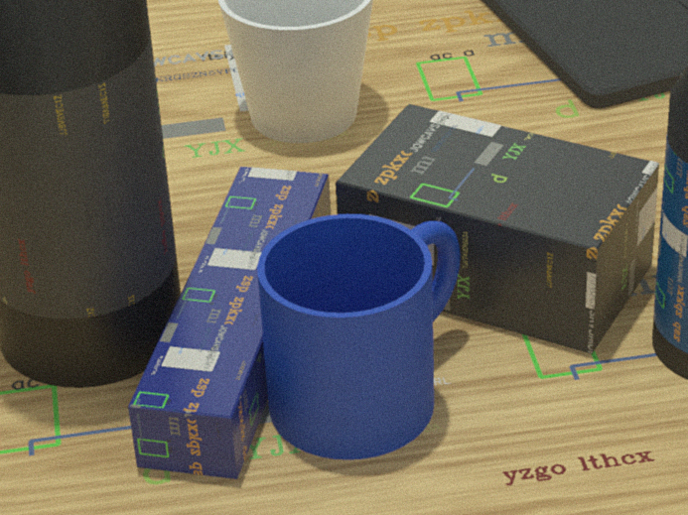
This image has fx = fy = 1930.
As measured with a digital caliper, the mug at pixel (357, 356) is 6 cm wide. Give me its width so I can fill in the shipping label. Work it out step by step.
Actual size ≈ 6.0 cm (your figure)
Answer: 6.0 cm
